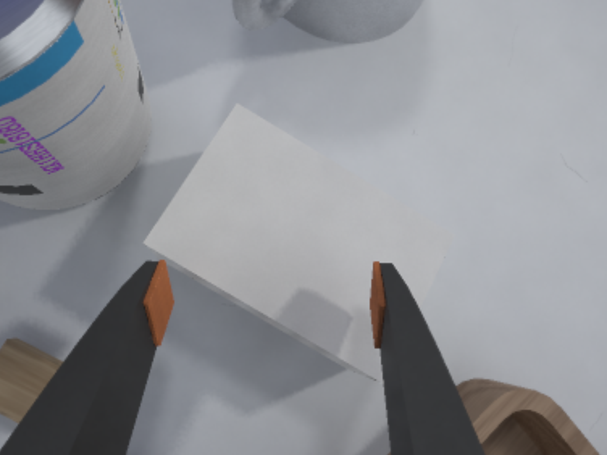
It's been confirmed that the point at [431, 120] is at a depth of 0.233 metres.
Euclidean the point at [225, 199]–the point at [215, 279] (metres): 0.026
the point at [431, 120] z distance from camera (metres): 0.233
